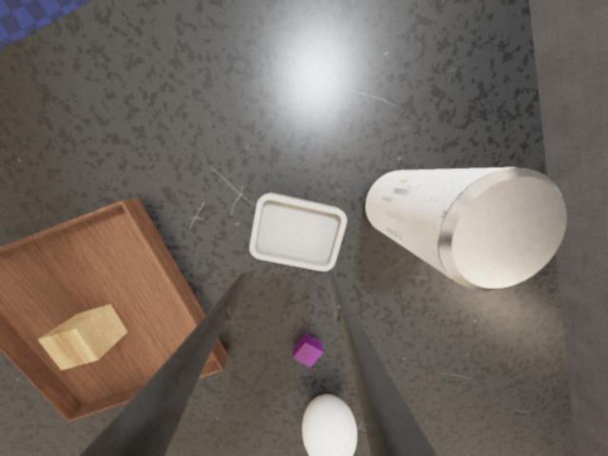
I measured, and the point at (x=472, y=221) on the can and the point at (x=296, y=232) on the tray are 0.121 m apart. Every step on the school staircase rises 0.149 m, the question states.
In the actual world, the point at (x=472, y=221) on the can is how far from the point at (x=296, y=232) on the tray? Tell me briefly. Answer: It comes to 0.121 m.
